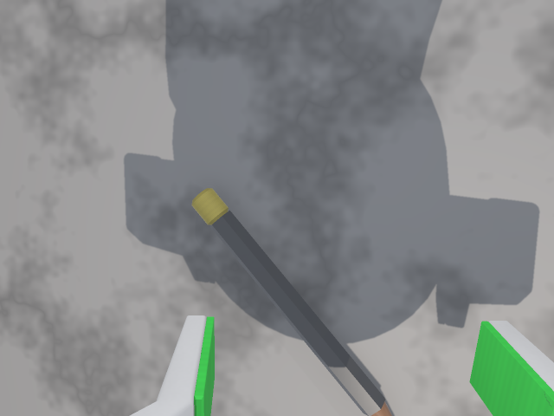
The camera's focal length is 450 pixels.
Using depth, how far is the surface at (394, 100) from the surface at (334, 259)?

roughly 5.1 cm

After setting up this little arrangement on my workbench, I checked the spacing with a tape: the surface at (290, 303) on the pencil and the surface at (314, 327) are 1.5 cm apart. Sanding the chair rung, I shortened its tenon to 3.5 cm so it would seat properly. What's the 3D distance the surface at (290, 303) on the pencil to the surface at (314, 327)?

1.5 cm

